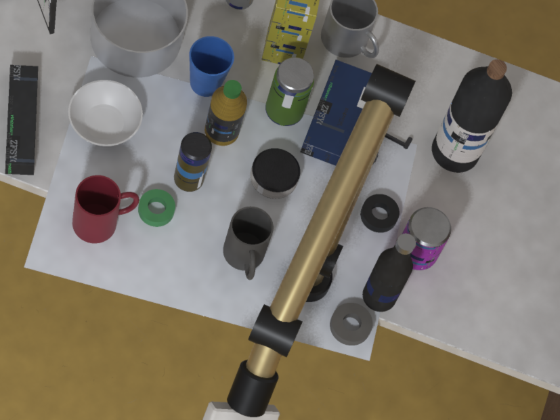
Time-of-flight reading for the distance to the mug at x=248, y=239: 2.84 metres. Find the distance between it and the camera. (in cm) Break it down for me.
Distance ~ 284.0 cm, as given
So the depth is 284.0 cm.
